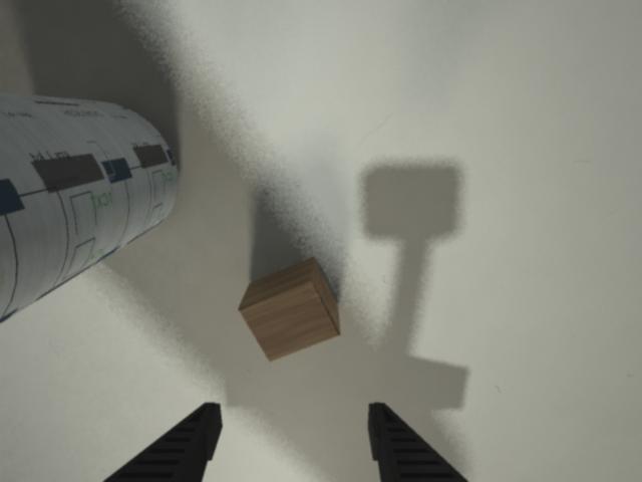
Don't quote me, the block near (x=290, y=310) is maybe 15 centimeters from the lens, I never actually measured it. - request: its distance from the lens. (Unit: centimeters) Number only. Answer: 16.8
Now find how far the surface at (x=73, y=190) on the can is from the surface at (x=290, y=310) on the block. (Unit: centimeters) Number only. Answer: 10.1
